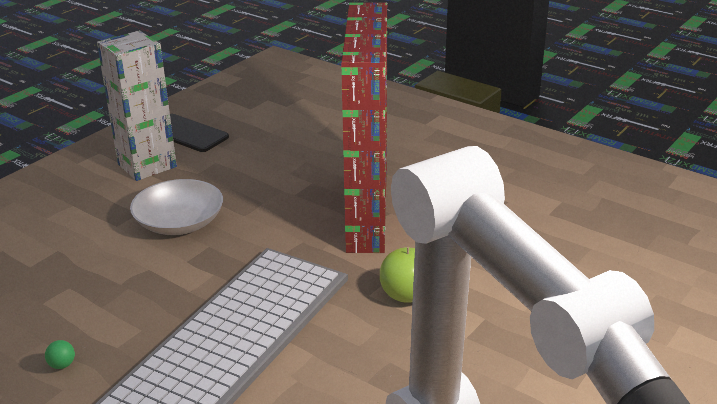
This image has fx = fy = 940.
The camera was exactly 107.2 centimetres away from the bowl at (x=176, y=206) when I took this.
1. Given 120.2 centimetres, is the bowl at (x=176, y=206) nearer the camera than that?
Yes
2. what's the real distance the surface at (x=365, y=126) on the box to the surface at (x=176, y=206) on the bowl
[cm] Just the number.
27.7
